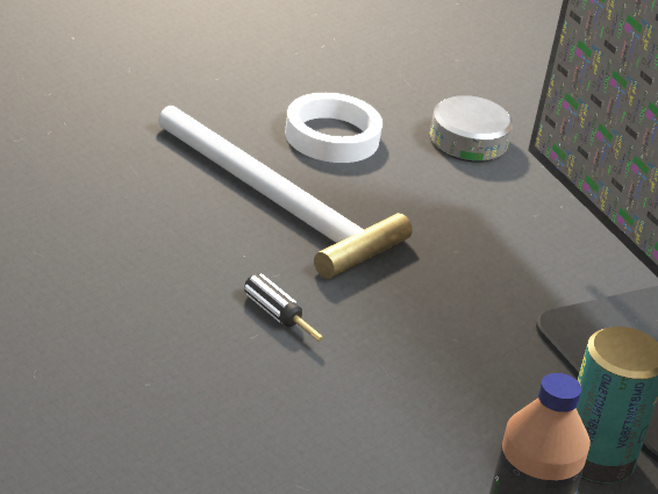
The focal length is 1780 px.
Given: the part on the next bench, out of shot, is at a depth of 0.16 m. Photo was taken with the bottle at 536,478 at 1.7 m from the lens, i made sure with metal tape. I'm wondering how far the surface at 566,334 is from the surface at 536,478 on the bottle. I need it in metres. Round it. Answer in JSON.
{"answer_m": 0.4}
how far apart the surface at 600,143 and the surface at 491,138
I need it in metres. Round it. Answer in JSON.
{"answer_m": 0.3}
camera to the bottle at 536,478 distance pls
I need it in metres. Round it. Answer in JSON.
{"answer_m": 1.7}
